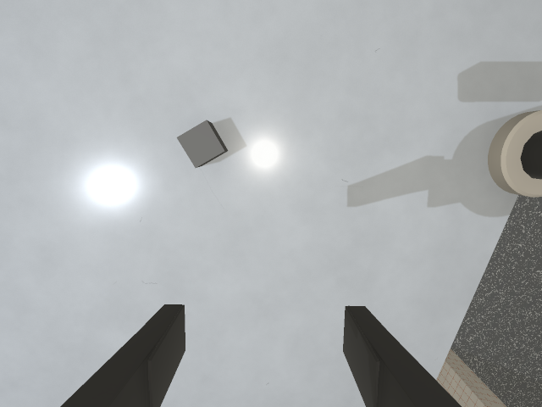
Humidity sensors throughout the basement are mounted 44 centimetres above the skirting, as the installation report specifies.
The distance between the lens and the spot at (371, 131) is 30 centimetres.
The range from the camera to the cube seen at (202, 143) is 26.3 centimetres.
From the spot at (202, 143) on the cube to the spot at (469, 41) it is 28.6 centimetres.
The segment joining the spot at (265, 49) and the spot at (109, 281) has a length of 29.7 centimetres.
